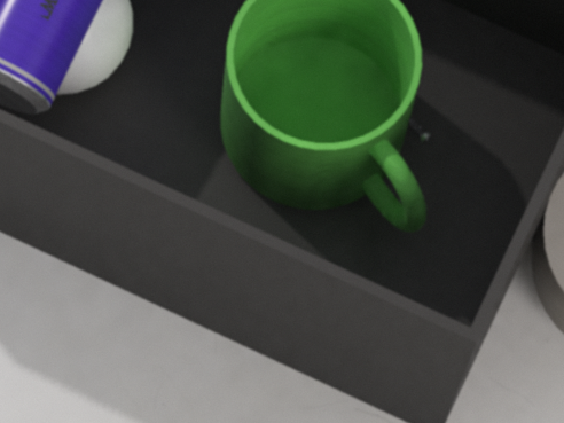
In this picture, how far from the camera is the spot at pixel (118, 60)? Roughly 1.56m.
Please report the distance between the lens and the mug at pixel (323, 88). Roughly 1.59m.
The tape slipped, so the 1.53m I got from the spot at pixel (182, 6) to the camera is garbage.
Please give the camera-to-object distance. Roughly 1.61m.
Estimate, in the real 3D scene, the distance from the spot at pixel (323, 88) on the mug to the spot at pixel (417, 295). Roughly 0.11m.
